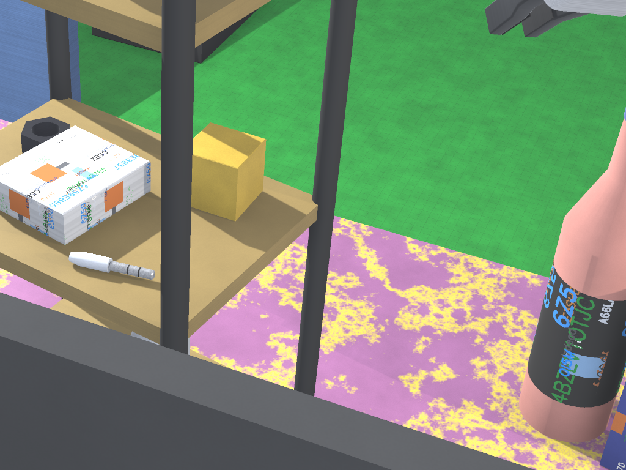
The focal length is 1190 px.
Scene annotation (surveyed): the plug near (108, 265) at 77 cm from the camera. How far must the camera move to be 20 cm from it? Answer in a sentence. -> That would be 57 cm.
